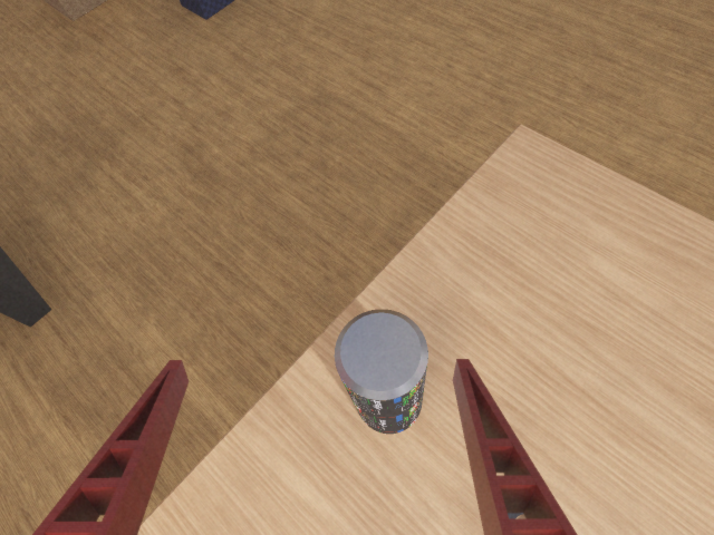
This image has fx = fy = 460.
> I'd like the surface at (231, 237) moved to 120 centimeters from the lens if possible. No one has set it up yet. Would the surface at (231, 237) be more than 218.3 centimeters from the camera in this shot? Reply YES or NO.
NO
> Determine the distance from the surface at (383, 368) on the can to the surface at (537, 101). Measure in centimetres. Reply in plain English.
Measured point to point, the surface at (383, 368) on the can and the surface at (537, 101) are 175.1 centimeters apart.
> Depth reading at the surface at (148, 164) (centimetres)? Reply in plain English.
The z-distance from the camera to the surface at (148, 164) is 176.7 centimeters.
